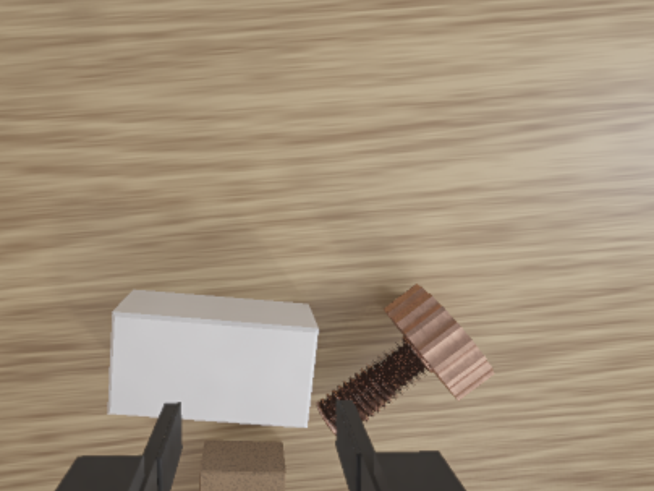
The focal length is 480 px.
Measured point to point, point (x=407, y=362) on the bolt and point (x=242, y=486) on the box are 4 inches apart.
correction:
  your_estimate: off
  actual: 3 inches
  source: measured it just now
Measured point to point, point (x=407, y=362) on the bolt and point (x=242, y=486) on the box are 3 inches apart.
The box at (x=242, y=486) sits 7 inches from the camera.
